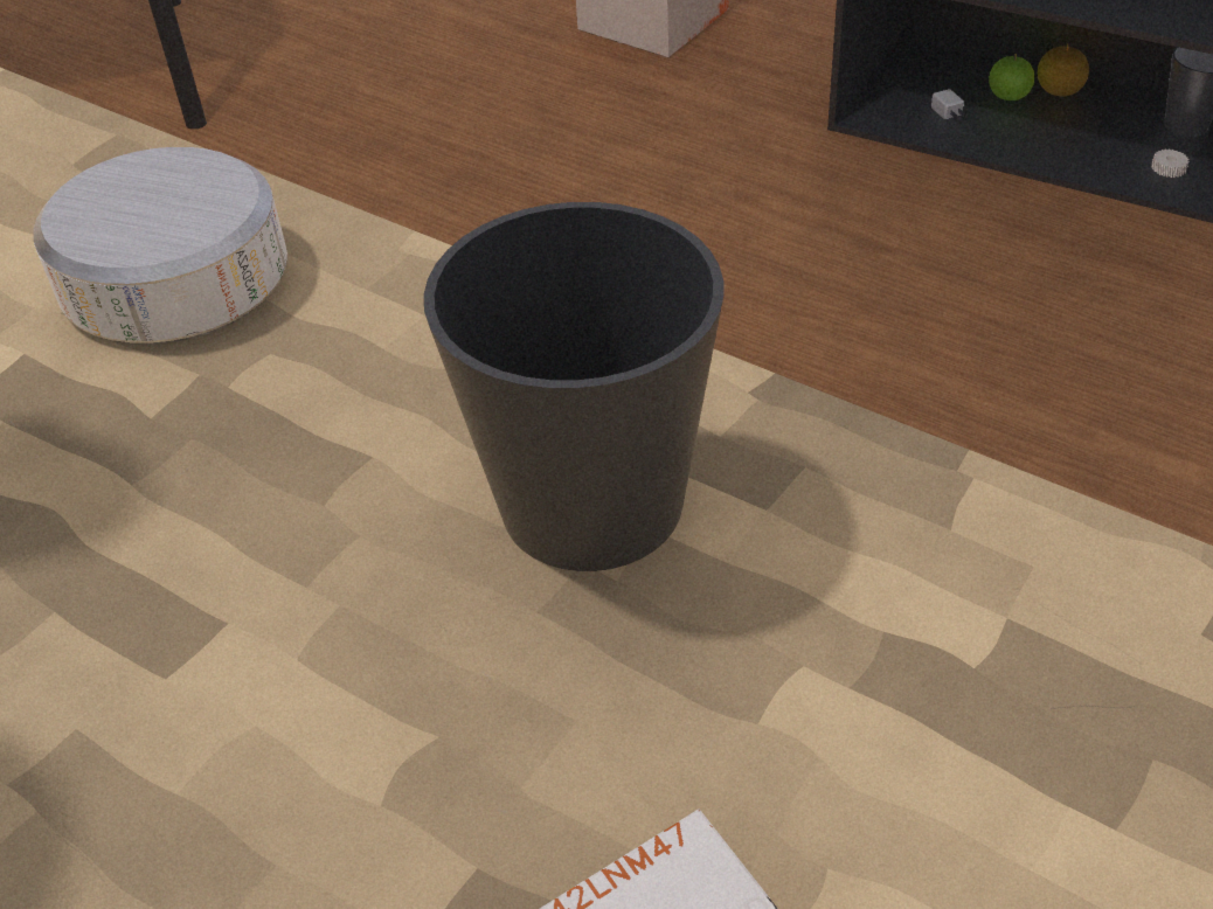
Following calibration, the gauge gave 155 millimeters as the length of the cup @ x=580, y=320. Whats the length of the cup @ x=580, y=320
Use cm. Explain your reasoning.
Actual size ~ 15.5 cm (from the question)
Answer: 15.5 cm
